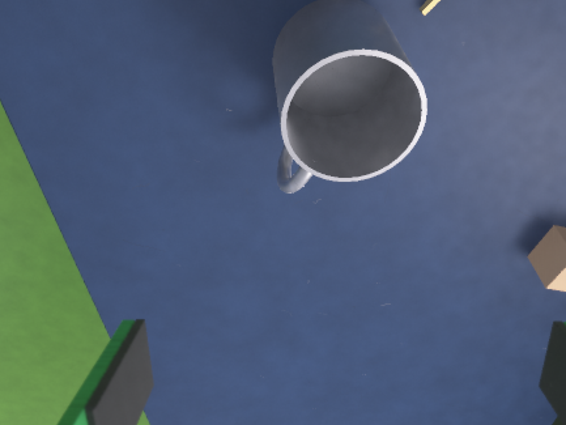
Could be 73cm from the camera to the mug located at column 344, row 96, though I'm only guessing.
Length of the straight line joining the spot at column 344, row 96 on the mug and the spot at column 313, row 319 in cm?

26cm

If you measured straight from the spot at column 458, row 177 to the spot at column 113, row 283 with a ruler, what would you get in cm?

32cm

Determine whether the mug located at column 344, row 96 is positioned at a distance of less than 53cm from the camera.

yep

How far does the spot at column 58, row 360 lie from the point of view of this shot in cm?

204cm

